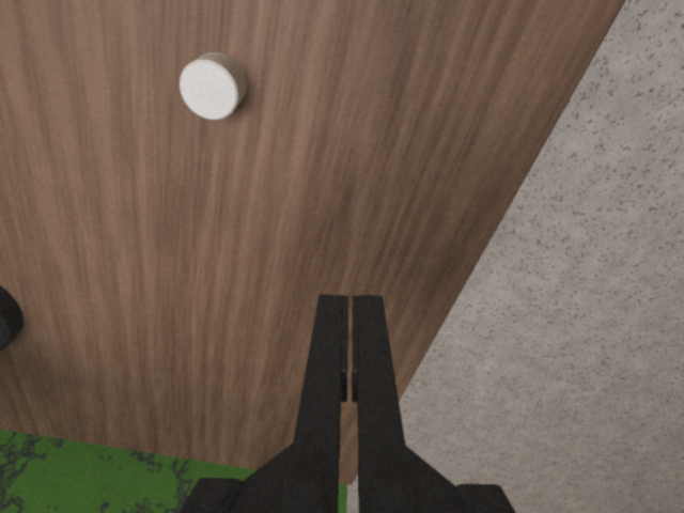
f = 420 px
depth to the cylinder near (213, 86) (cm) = 21.2
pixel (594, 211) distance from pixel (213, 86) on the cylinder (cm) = 117.8
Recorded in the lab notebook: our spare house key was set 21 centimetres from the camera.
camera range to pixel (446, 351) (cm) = 146.5
